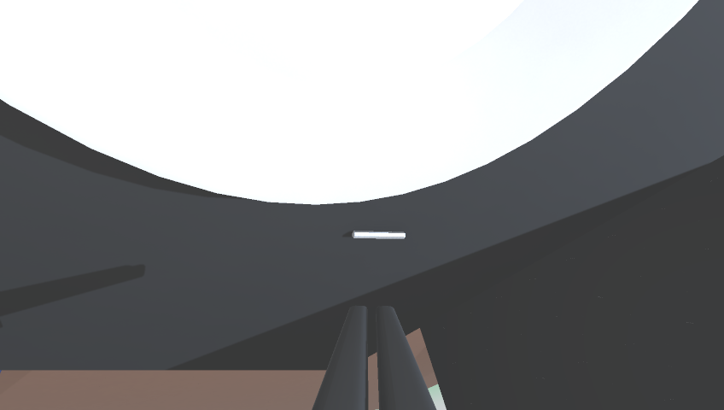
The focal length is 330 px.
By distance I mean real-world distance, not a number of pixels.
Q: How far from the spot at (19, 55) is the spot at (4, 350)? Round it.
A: 25 cm.
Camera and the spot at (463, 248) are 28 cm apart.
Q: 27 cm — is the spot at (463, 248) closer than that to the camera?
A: Nope.
